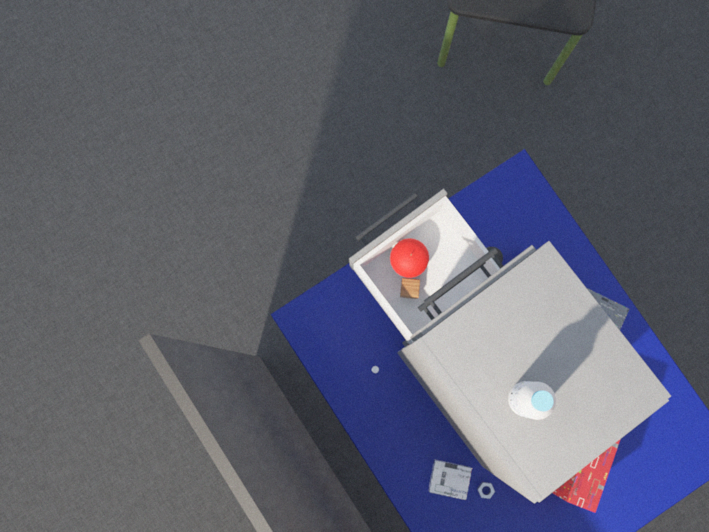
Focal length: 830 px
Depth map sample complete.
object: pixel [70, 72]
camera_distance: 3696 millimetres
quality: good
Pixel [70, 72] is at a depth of 3696 millimetres.
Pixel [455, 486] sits 2277 millimetres from the camera.
